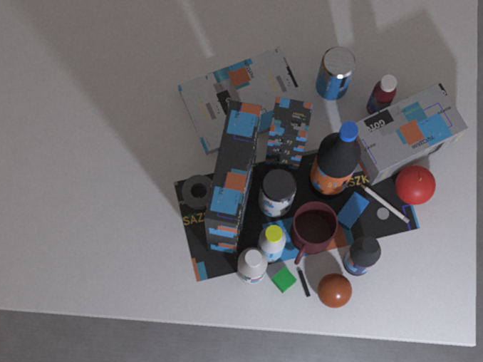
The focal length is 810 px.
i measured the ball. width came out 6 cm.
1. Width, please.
6 cm
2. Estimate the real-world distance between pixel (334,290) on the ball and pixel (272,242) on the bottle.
15 cm
